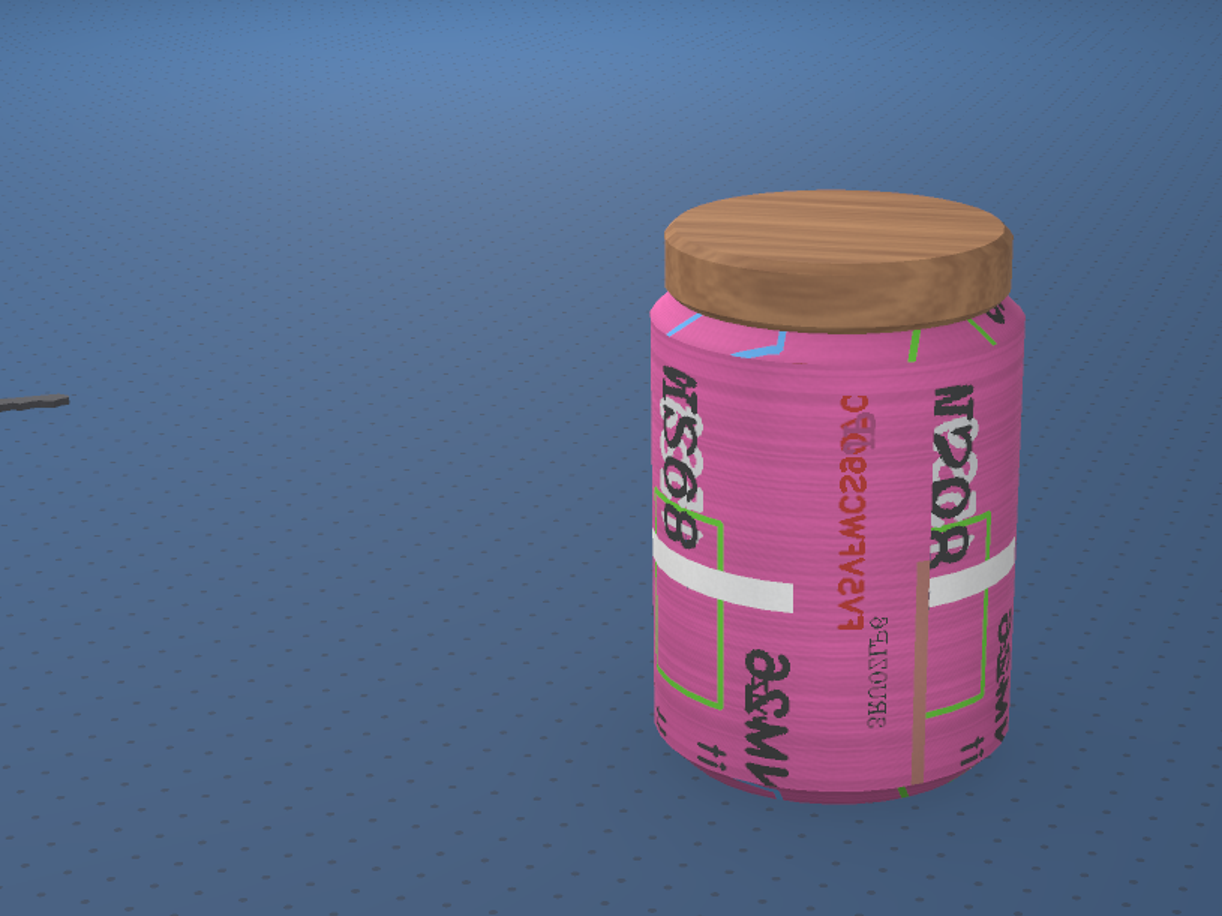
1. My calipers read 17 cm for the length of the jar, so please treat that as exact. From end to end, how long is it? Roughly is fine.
The span of the jar along its longest direction is 17 cm.
